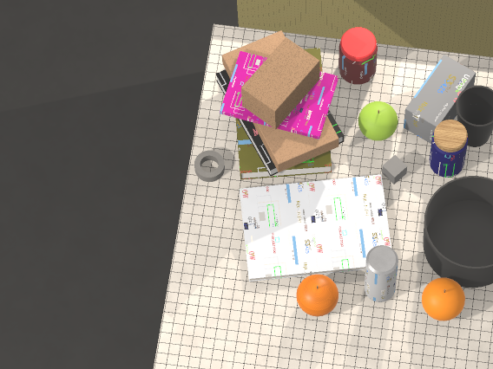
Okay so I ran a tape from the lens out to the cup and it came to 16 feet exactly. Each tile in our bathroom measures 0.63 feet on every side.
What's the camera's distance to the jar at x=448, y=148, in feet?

Depth: 15.4 feet.

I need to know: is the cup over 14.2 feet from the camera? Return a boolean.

true

